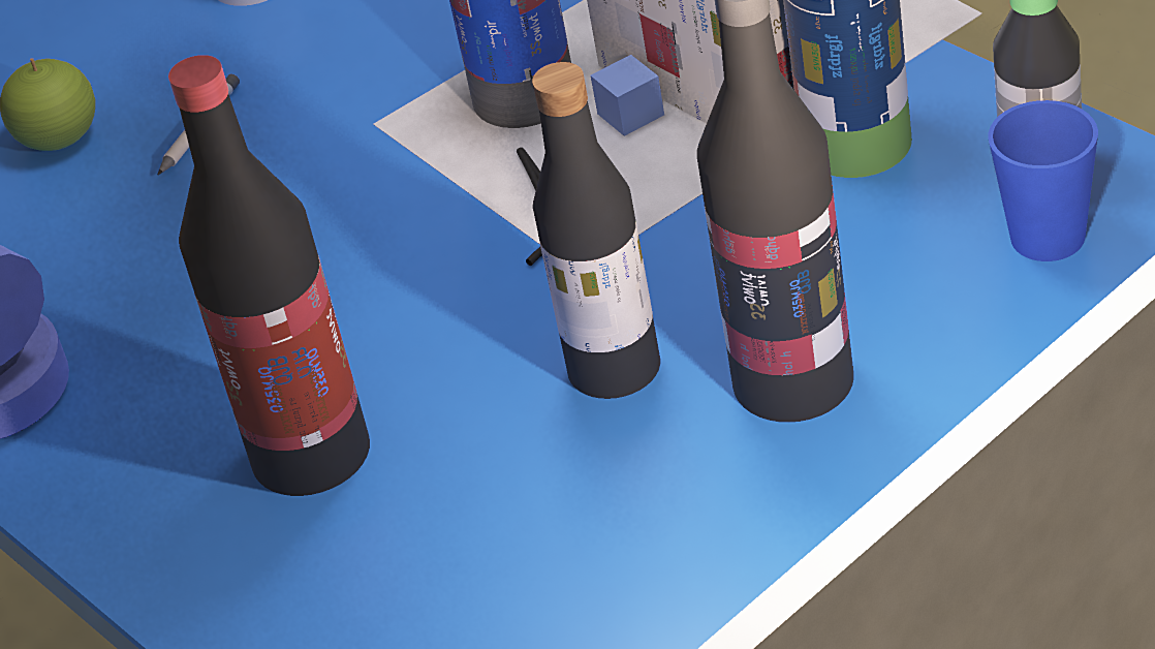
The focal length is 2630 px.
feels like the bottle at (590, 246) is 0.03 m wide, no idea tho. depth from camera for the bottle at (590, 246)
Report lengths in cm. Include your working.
Actual span: about 5.9 cm
Edges: (540, 239), (636, 220)
Apparent span = sqrt((636 - 540)^2 + (239 - 220)^2) = 98 px
Depth = focal length * actual span / apparent span = 2630 * 5.9 / 98 = 158.3 cm
